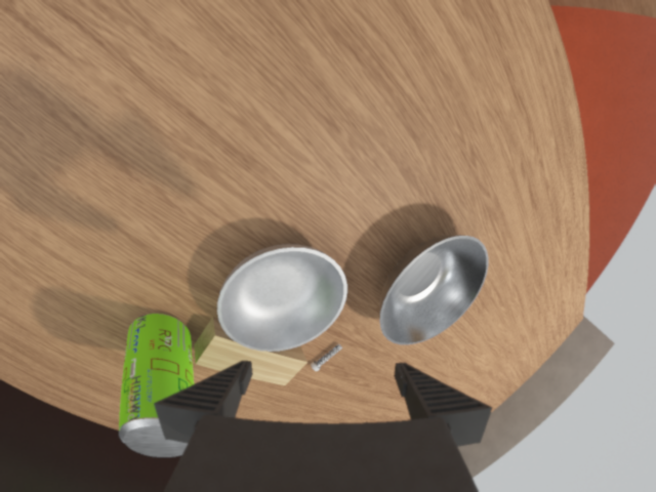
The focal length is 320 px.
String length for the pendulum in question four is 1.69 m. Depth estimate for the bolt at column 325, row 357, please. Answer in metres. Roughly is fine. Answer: 0.38
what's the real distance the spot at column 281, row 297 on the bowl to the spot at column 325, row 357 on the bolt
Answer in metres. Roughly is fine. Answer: 0.12
